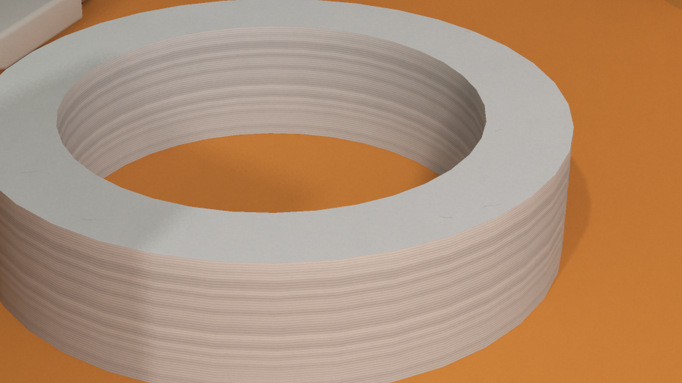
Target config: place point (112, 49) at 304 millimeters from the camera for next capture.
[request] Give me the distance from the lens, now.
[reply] about 288 millimeters
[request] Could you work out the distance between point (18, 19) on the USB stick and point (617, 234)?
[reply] about 148 millimeters
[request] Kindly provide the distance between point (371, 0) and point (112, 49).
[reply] about 105 millimeters
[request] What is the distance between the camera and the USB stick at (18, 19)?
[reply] about 340 millimeters
